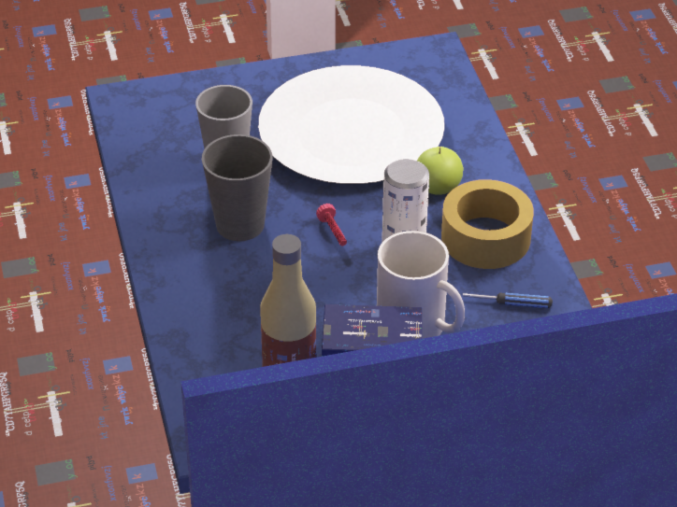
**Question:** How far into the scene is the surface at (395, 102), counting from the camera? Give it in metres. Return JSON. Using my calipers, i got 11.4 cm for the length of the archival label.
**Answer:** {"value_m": 2.42}

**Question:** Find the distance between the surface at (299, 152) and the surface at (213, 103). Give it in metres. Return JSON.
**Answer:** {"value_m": 0.13}

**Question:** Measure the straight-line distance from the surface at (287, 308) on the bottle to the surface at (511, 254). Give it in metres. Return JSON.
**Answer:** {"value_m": 0.38}

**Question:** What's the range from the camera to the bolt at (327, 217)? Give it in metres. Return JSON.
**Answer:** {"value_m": 2.25}

